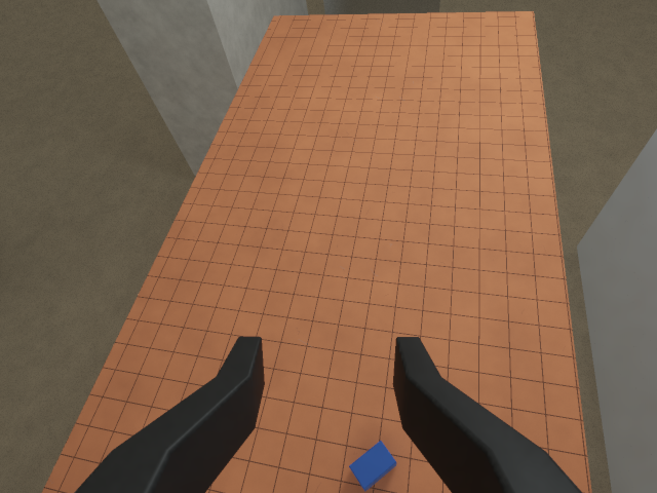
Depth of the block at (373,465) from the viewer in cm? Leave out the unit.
36.2
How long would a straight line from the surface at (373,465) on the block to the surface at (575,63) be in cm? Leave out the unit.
201.7
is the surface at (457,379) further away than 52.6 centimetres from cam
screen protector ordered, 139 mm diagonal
no
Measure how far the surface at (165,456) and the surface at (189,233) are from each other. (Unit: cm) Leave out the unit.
51.8
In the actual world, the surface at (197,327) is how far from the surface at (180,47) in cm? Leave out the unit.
97.2
